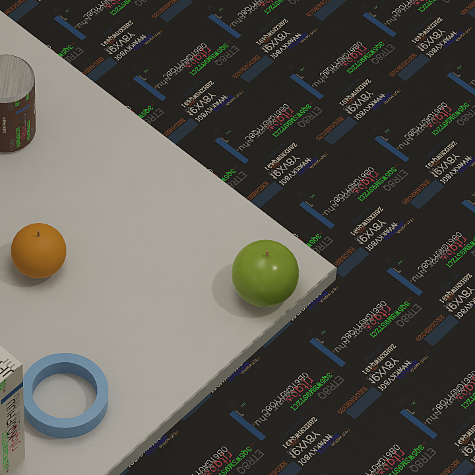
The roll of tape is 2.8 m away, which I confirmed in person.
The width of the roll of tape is 0.08 m.
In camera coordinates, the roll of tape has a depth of 2.8 m.
